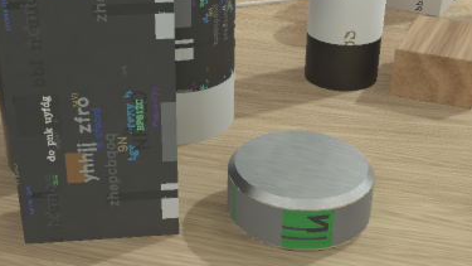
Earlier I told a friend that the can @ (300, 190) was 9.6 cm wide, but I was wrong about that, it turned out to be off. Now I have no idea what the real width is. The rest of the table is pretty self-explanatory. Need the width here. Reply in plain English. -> Something like 8.1 cm.
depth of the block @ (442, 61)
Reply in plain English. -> 55.9 cm or so.
